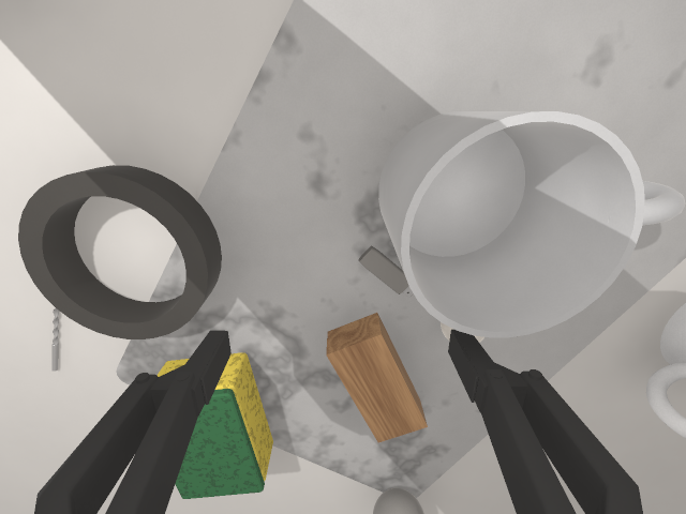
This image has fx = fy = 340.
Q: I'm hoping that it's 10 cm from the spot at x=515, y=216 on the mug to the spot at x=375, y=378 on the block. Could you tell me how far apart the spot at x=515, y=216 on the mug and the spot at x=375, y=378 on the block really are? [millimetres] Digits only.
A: 130
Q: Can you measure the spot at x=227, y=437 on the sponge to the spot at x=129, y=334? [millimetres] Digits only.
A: 88
